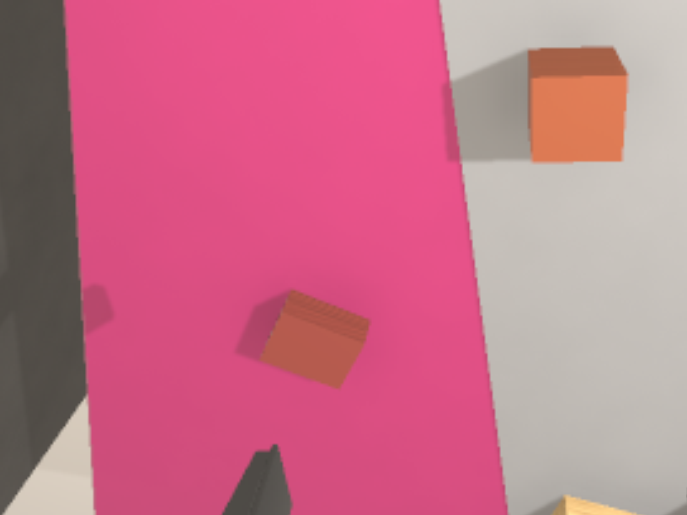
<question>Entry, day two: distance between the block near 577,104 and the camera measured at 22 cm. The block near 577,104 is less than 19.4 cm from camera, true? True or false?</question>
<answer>False</answer>
